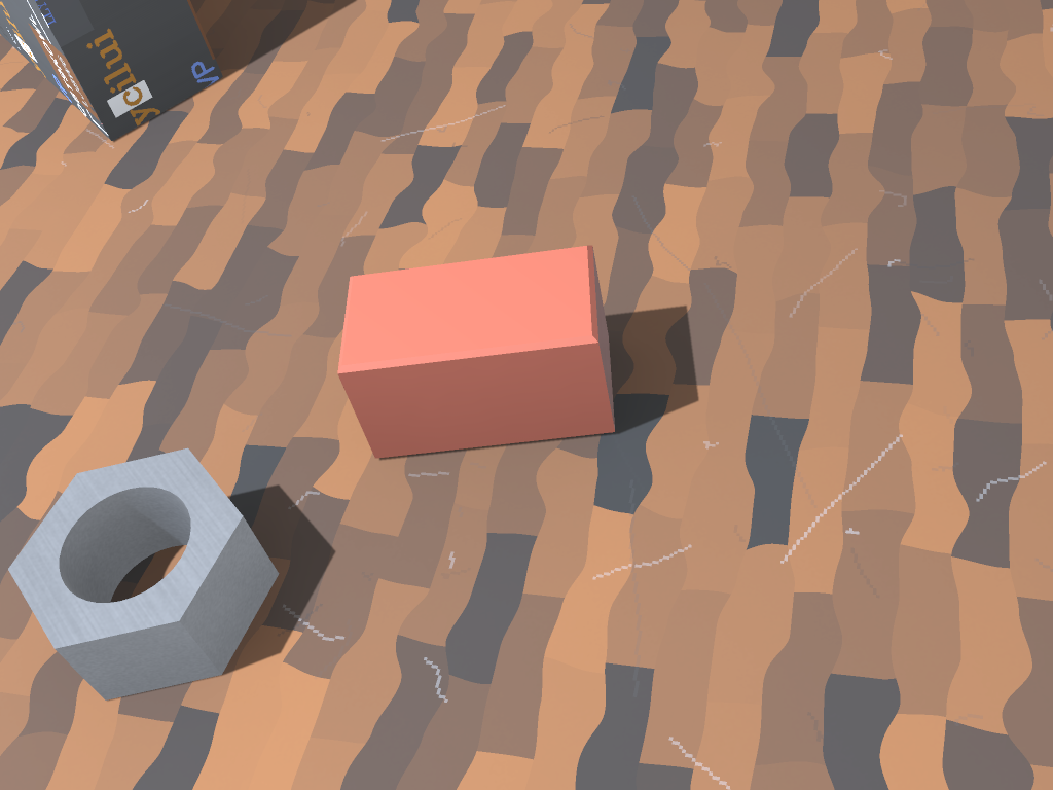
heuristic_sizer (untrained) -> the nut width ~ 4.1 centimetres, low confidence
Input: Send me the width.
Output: approx. 3.8 centimetres
